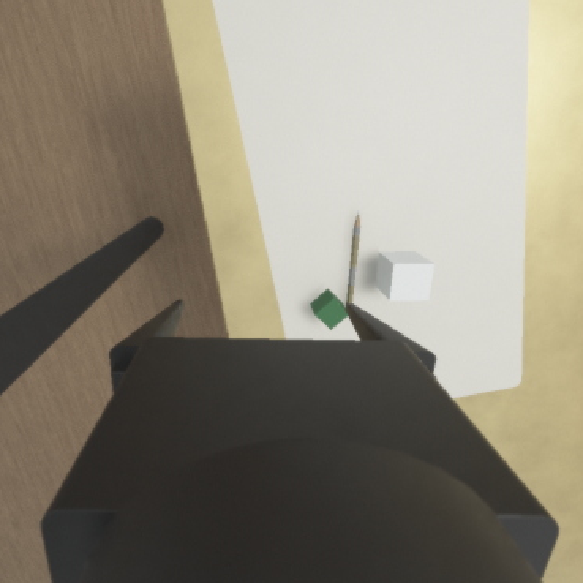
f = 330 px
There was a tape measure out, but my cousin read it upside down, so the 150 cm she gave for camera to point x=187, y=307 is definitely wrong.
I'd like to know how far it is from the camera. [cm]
133.4 cm

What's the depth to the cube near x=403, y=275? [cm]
34.6 cm

